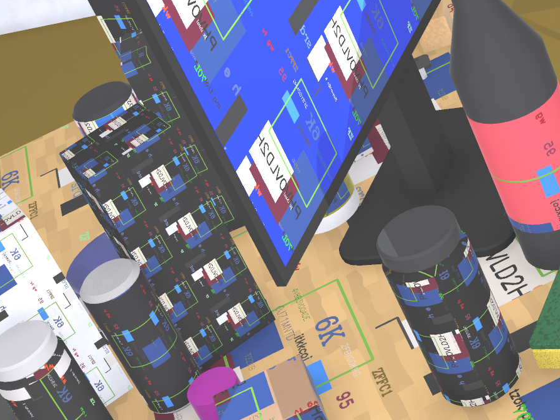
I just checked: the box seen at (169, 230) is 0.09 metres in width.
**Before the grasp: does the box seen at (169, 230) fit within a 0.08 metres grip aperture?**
no

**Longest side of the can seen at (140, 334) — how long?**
0.16 metres end to end.

